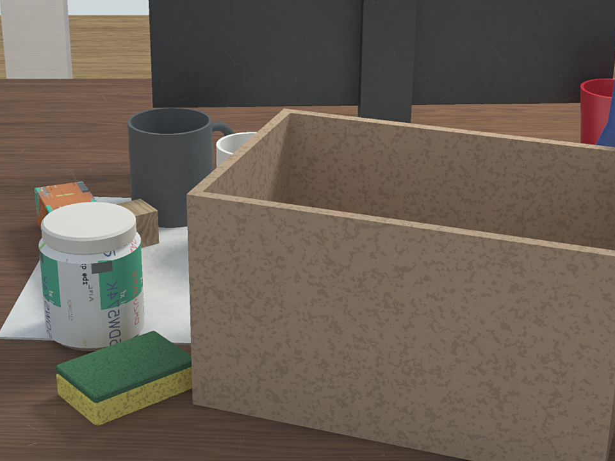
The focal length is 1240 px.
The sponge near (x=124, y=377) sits 91 cm from the camera.
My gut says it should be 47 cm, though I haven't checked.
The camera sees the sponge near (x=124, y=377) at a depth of 91 cm.
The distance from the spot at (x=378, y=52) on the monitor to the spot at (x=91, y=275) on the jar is 47 cm.
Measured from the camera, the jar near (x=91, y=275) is 96 cm away.
